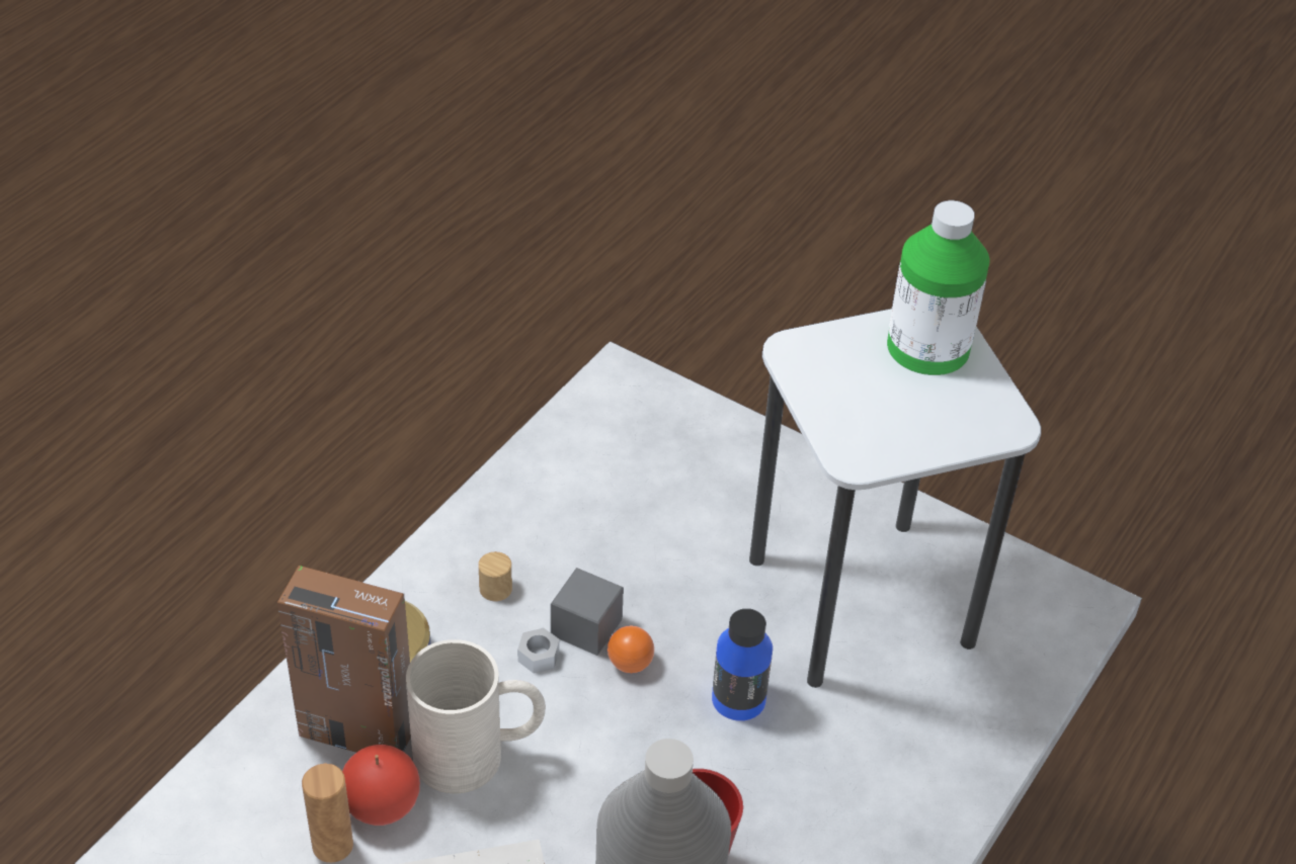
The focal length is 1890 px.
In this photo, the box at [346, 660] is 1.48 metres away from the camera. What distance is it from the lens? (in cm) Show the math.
Distance ~ 148.0 cm (as stated)
So the depth is 148.0 cm.
